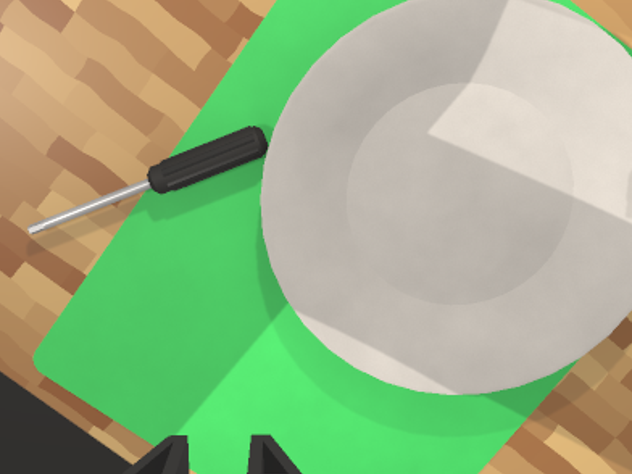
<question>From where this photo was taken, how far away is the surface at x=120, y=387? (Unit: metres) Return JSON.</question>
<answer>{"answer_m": 0.446}</answer>
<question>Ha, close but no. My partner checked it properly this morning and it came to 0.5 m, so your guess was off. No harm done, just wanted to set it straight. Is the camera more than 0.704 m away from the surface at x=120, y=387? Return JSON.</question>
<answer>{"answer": false}</answer>
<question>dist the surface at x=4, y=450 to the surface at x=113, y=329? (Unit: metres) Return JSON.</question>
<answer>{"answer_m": 1.144}</answer>
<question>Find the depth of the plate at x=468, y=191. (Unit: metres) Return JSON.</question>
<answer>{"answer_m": 0.465}</answer>
